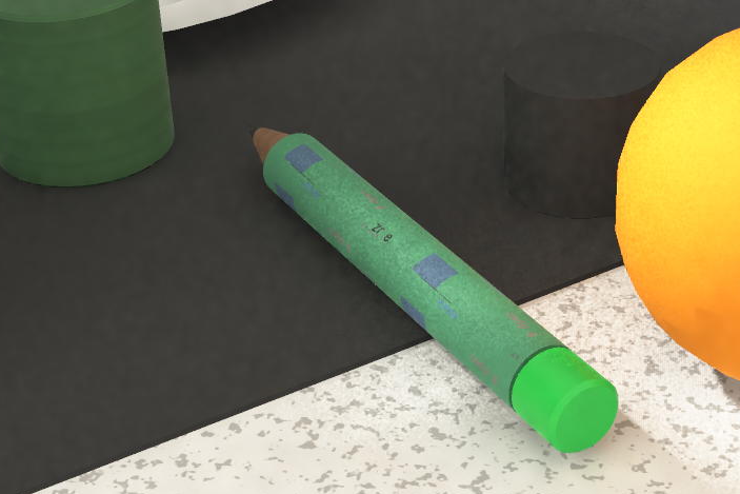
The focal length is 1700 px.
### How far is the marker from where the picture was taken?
349 millimetres or so.

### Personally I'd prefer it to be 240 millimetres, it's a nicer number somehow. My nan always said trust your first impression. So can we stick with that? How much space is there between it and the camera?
Maybe 349 millimetres.

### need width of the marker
16 millimetres or so.

